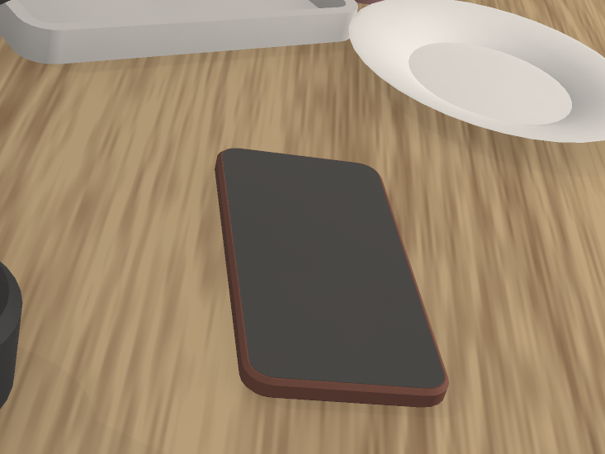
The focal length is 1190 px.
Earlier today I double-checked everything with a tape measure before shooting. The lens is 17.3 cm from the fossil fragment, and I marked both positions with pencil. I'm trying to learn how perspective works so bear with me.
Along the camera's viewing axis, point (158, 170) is 48.9 cm out.
